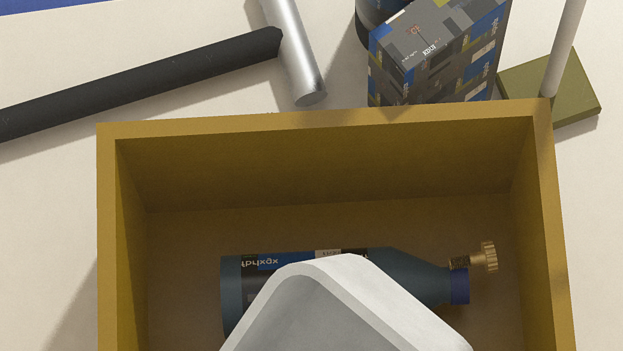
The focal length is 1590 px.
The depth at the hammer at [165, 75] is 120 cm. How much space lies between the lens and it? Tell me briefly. Depth: 120 cm.
